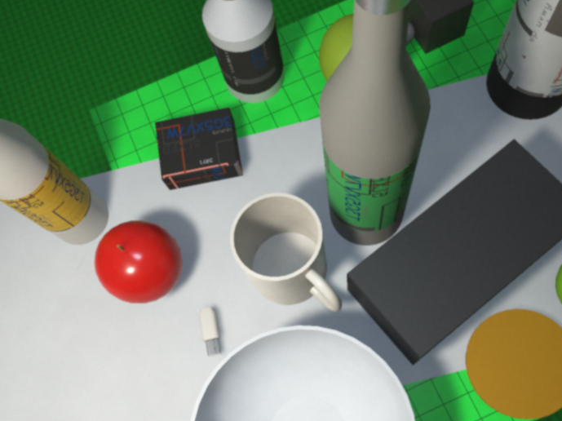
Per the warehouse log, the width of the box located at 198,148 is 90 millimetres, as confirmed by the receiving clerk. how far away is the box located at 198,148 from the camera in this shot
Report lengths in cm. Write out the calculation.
Physical size ≈ 9.0 cm (given)
Edges: (159, 156), (237, 141)
Apparent size = √((237 − 159)² + (156 − 141)²) = 79 px
Focal length ≈ 520 px
Distance from the camera = focal length × physical size / apparent size = 520 × 9.0 / 79 = 59.2 cm
